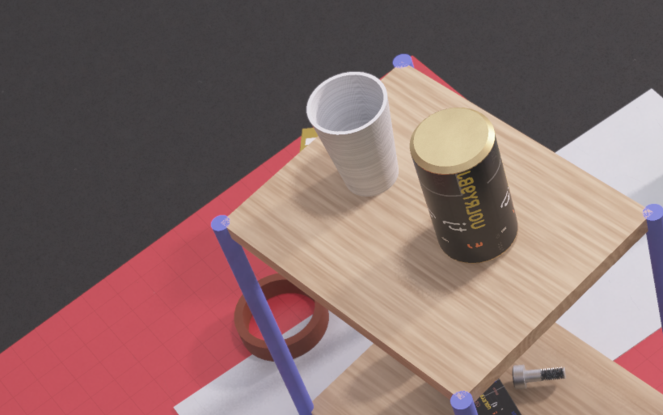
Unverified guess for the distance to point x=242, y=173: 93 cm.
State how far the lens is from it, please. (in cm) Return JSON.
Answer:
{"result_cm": 286}
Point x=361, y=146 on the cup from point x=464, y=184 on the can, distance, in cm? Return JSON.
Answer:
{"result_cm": 12}
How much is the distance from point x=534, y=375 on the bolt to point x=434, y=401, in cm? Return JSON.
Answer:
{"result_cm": 10}
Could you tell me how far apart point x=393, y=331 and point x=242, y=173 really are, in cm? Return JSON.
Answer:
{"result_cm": 144}
